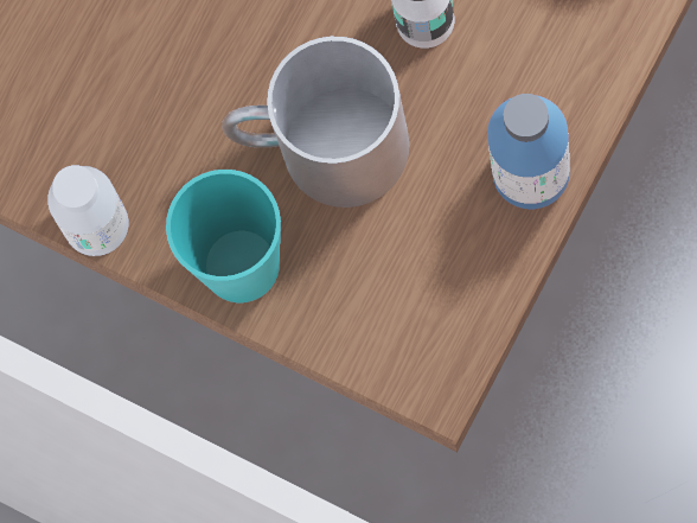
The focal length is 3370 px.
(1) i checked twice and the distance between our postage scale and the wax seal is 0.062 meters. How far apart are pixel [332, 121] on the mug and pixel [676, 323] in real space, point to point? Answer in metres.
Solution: 0.8 meters
